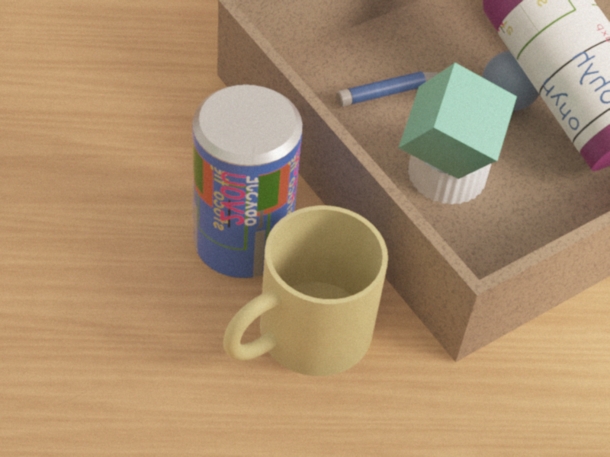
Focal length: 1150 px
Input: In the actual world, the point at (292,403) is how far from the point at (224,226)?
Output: 11.8 cm.
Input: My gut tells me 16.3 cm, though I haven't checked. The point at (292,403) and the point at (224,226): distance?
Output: 11.8 cm.
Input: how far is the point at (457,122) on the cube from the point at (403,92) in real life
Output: 14.7 cm.
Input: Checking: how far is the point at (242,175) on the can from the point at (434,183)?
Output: 17.8 cm.
